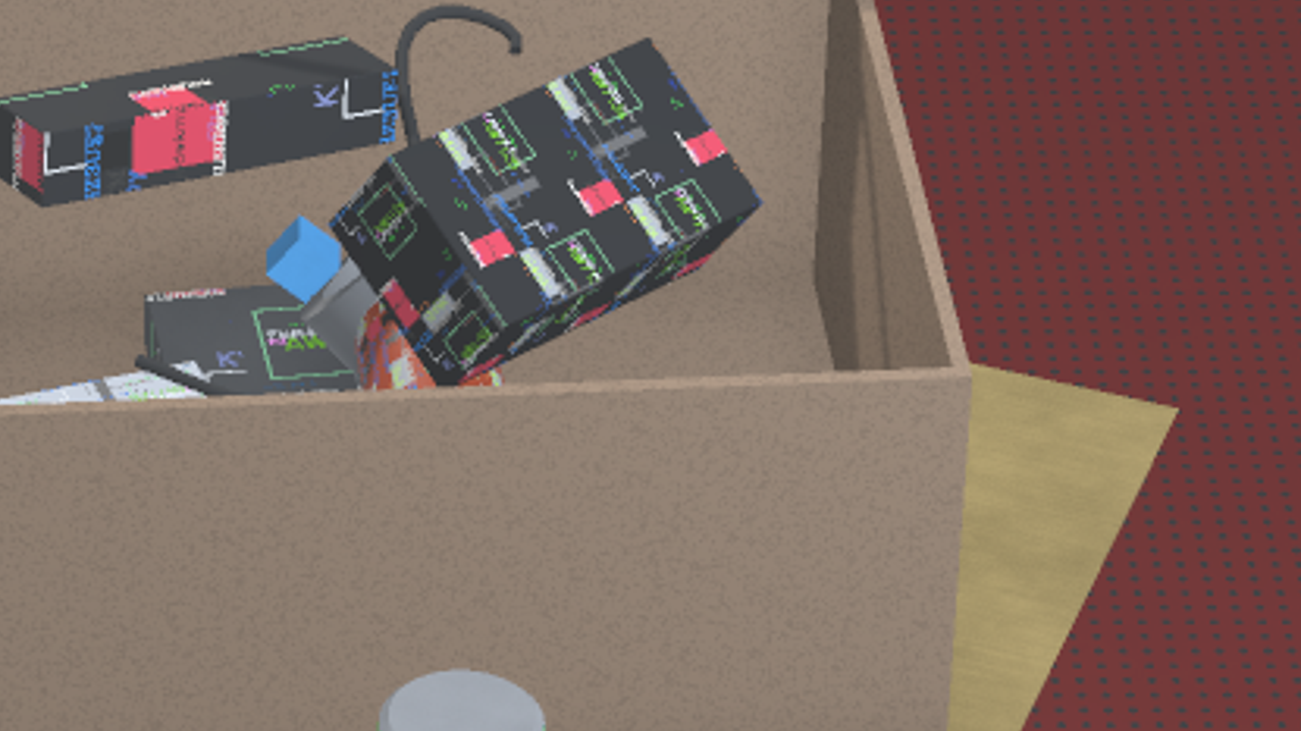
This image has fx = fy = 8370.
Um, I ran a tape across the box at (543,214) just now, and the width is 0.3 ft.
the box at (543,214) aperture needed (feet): 0.3
